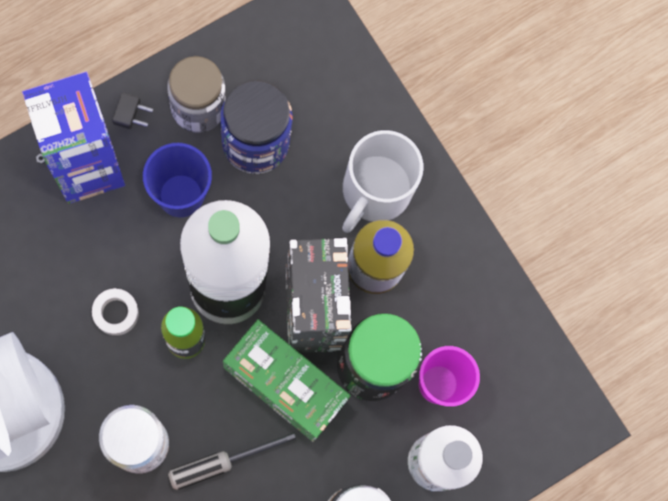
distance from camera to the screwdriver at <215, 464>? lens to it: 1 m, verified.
1 m

